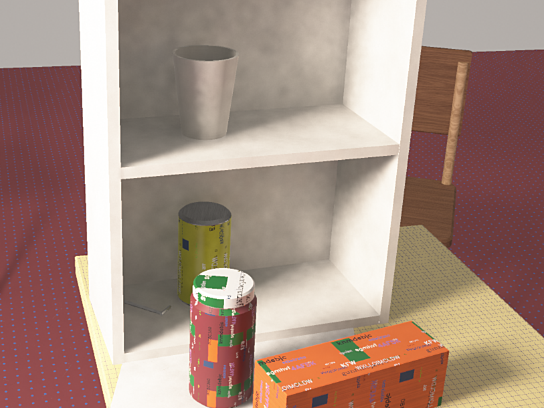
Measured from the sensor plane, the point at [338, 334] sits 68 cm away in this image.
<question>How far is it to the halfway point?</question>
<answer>34 cm.</answer>
